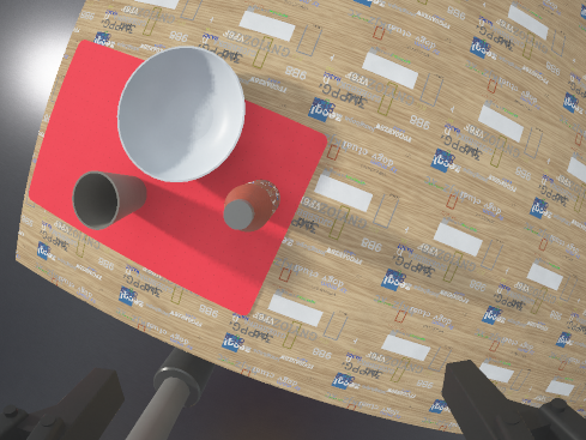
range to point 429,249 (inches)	21
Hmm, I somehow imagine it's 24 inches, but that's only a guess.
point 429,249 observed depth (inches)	21
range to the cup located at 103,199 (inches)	20
